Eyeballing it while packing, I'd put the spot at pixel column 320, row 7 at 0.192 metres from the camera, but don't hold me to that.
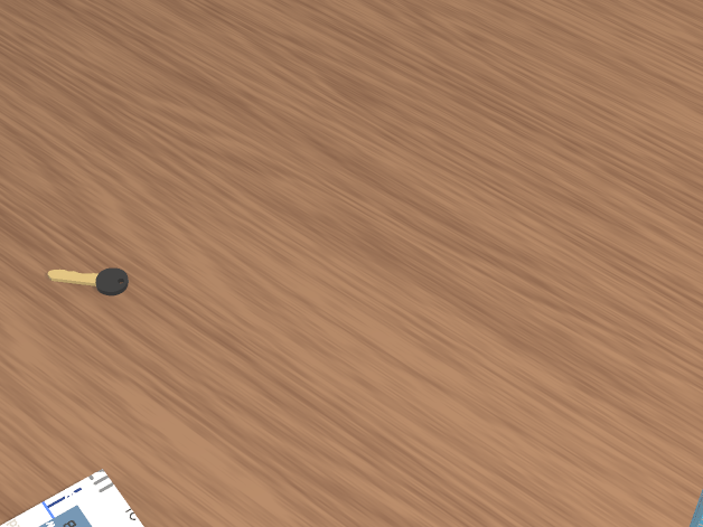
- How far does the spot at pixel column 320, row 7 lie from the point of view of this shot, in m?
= 1.023
